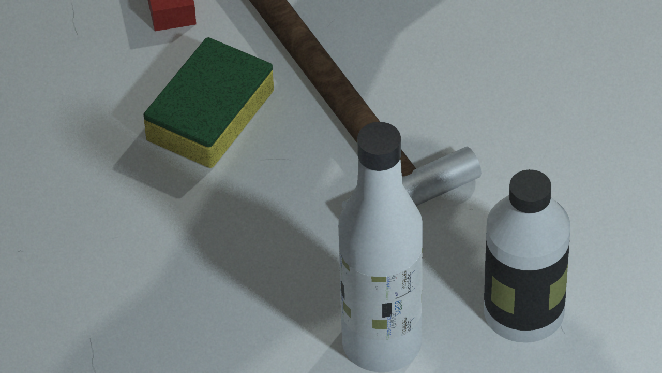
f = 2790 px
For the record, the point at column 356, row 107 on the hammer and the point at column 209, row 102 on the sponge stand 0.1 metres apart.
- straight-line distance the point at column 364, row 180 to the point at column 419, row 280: 0.1 metres
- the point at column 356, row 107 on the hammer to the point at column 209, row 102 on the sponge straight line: 0.1 metres
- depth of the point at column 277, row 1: 2 metres
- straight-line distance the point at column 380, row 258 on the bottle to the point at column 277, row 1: 0.3 metres
